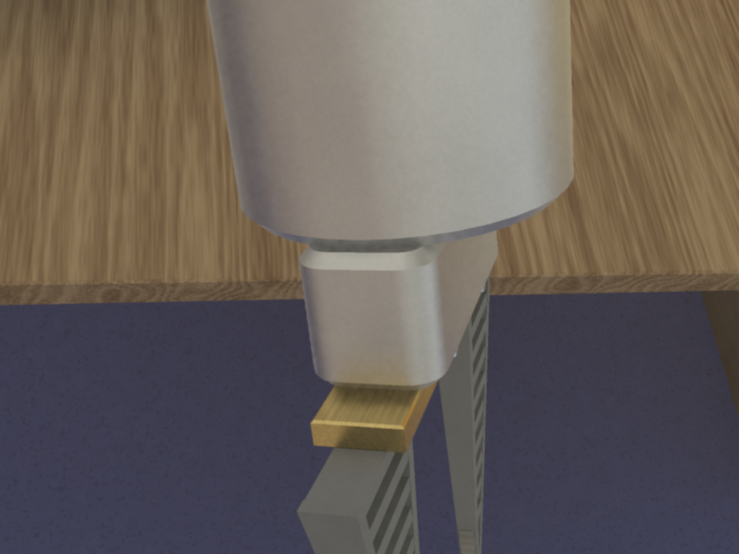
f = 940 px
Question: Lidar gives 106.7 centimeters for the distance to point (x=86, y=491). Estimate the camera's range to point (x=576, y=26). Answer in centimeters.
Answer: about 64.6 centimeters

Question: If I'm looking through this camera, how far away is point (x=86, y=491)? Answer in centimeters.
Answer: 106.7 centimeters

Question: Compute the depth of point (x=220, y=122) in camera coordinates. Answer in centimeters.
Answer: about 56 centimeters

